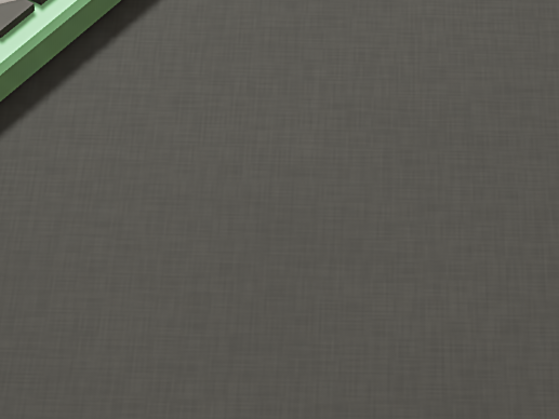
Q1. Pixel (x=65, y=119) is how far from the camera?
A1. Roughly 70.5 cm from the viewpoint.

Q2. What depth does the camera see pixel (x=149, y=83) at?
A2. 71.5 cm or so.

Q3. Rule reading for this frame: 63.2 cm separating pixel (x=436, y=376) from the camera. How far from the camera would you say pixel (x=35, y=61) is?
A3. The depth is 71.5 cm.

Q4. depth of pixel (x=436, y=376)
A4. The depth is 63.2 cm.

